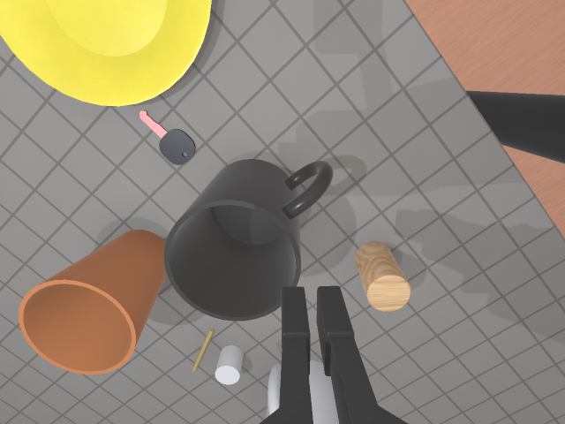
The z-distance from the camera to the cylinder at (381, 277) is 0.251 m.
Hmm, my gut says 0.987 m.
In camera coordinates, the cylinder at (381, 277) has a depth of 0.251 m.
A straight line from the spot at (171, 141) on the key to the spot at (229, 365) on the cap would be 0.217 m long.
